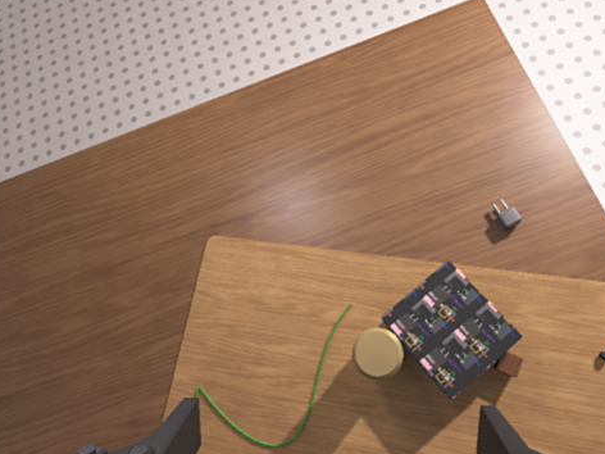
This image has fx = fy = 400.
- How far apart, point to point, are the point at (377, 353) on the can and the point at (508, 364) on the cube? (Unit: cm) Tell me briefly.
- 18.9 centimetres
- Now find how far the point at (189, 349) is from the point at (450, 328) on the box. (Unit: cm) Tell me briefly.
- roughly 37.3 centimetres
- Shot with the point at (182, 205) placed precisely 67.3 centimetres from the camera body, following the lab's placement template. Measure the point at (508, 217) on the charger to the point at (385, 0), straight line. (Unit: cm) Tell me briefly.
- 124.8 centimetres
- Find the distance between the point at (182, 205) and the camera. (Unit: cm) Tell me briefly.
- The camera is 67.3 centimetres from the point at (182, 205).
